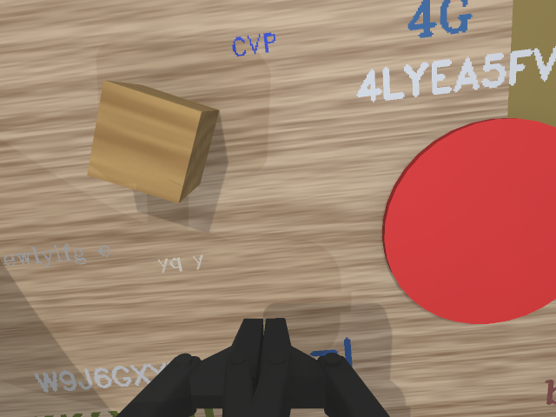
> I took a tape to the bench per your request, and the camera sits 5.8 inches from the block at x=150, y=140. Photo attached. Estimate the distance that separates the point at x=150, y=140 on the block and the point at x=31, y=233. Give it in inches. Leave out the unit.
4.2
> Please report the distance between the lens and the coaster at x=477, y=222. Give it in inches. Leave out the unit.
7.4
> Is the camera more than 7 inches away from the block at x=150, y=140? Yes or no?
No.
